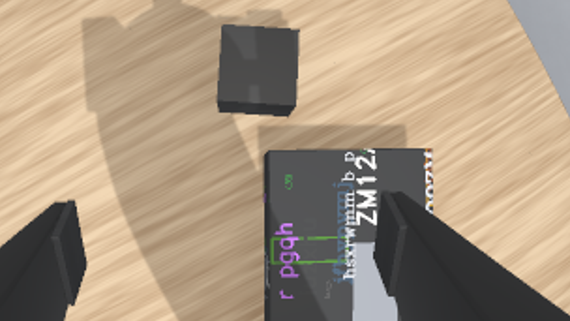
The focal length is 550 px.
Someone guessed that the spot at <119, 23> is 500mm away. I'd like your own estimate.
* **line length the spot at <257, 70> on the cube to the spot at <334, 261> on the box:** 127mm
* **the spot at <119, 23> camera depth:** 386mm
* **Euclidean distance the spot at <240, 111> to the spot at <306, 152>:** 69mm
